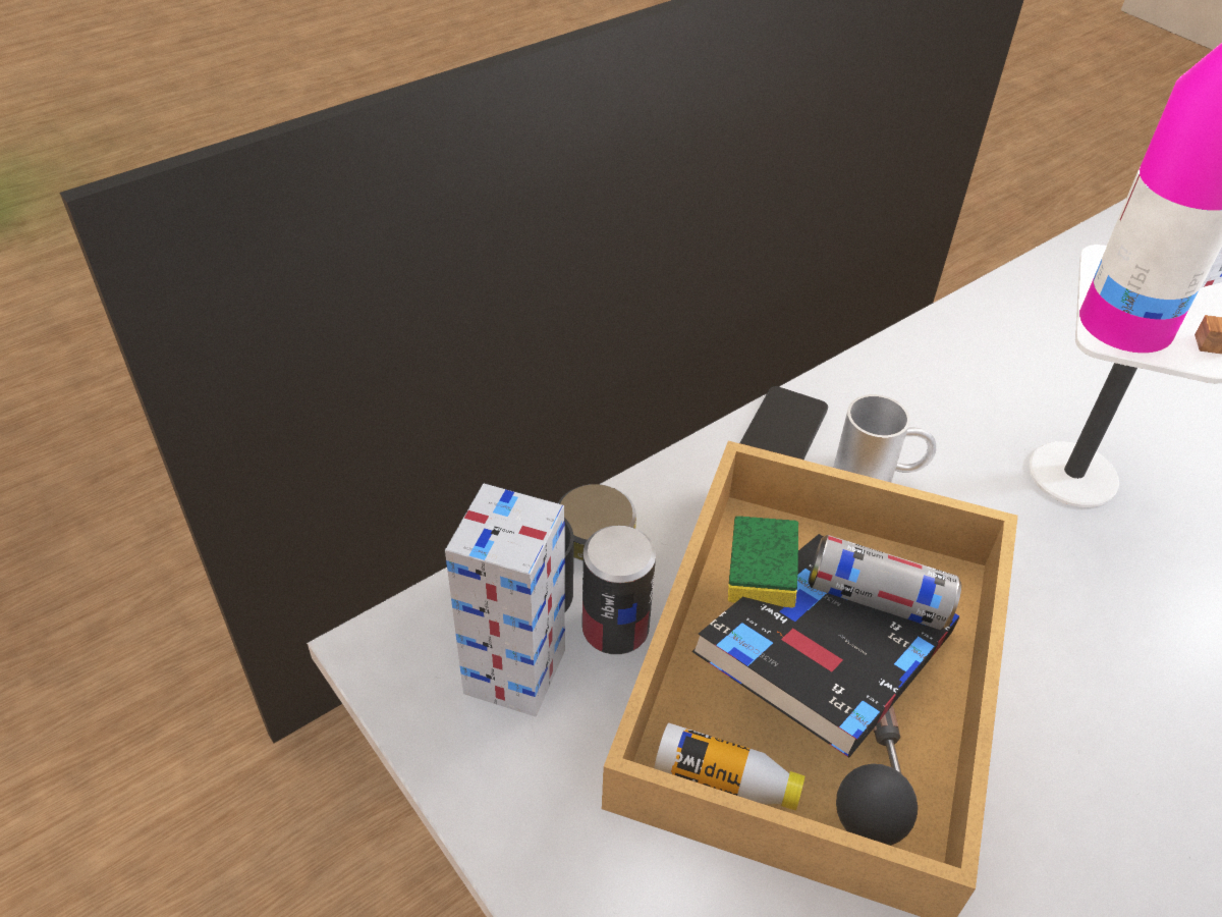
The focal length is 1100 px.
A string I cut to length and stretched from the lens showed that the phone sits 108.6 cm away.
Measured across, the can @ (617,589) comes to 5.4 cm.
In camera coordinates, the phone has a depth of 108.6 cm.
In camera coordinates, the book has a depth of 82.9 cm.
